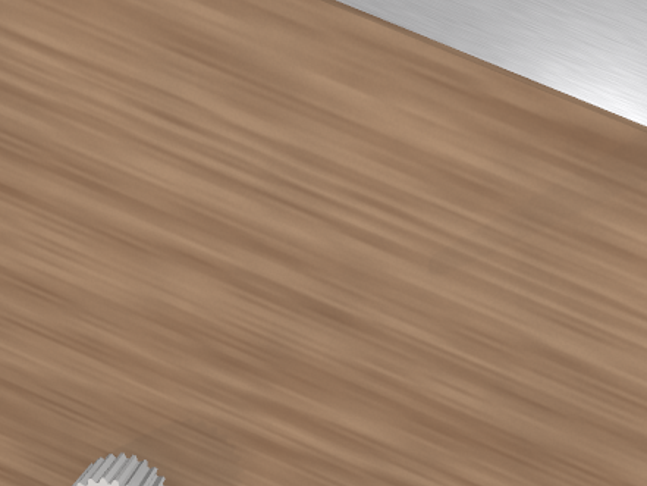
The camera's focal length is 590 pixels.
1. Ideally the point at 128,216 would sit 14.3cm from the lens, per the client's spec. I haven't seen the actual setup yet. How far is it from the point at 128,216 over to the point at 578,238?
The Euclidean distance from the point at 128,216 to the point at 578,238 measures 13.6cm.
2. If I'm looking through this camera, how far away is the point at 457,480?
In camera coordinates, the point at 457,480 has a depth of 18.9cm.
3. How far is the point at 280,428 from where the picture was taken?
The range from the camera to the point at 280,428 is 18.9cm.
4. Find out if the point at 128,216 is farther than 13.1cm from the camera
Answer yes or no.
Yes.
